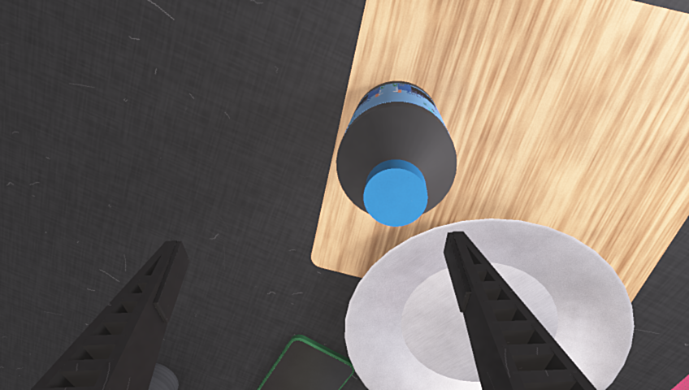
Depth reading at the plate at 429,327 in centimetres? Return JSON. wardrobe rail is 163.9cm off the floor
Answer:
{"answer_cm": 39.5}
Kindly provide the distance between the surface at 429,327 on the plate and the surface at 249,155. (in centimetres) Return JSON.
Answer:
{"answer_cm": 24}
